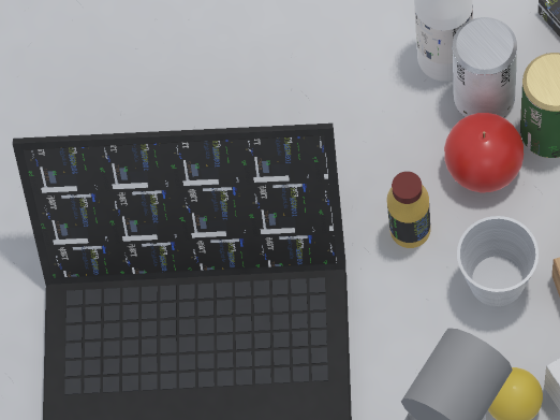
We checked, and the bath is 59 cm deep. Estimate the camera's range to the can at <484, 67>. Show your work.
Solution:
Physical span ≈ 6.3 cm
Edges: (453, 67), (515, 67)
Span in pixels = 515 − 453 = 62 px
Focal length ≈ 2010 px
Depth = focal length × physical span ÷ span in pixels = 2010 × 6.3 ÷ 62 = 204.2 cm
